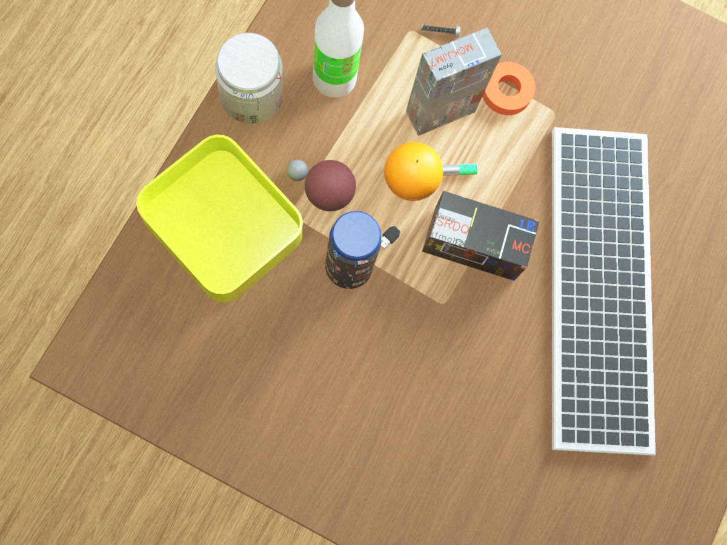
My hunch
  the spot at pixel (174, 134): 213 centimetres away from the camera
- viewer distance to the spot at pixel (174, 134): 212 centimetres.
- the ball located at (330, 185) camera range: 120 centimetres.
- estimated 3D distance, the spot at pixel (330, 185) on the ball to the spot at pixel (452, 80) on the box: 20 centimetres.
